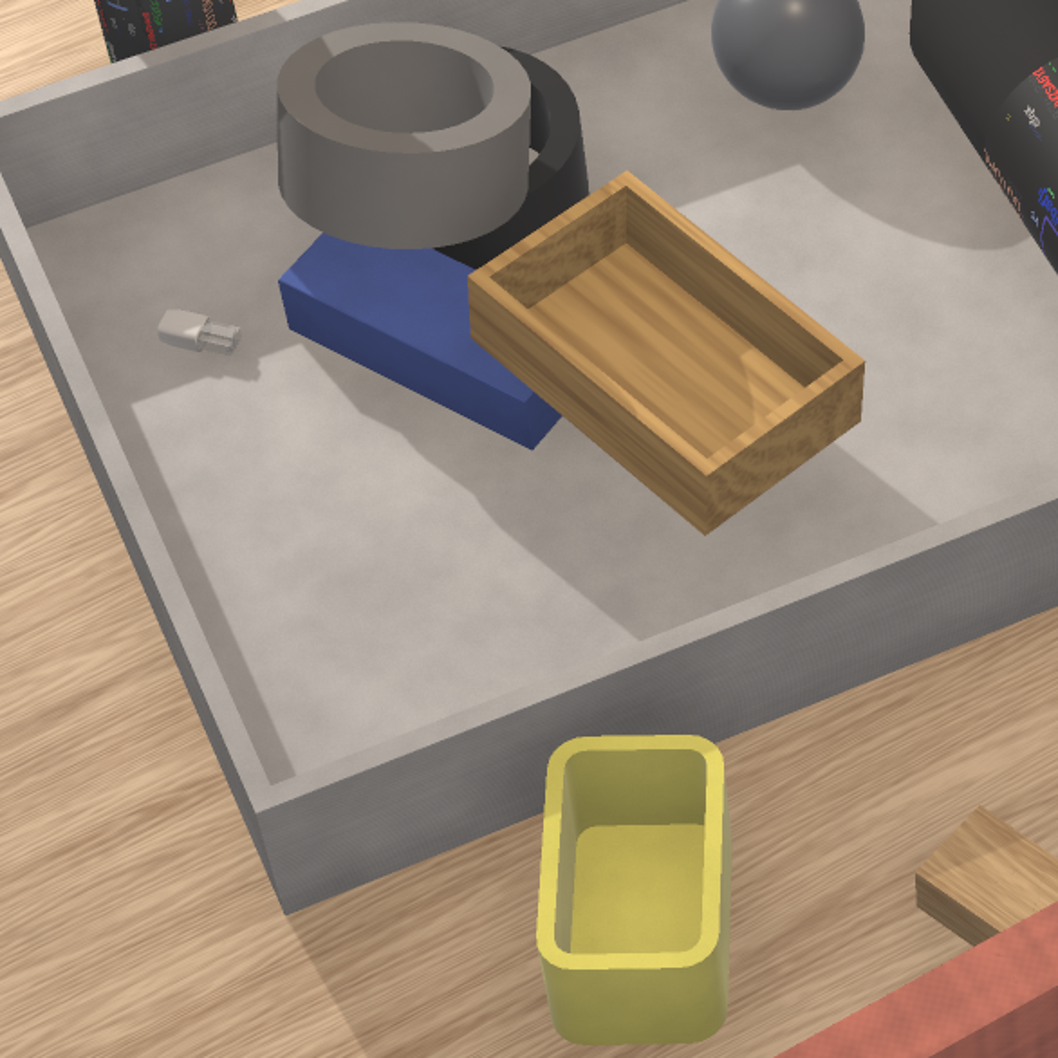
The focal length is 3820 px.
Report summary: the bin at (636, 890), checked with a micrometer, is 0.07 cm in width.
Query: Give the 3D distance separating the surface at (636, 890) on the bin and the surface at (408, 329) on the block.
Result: That's roughly 0.28 m.
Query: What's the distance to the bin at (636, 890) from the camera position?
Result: That's 1.51 m.
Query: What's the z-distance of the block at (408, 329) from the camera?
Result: It's roughly 1.64 m from the lens.
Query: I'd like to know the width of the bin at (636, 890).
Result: Roughly 0.07 m. The 0.07 cm figure must have the wrong number or unit.
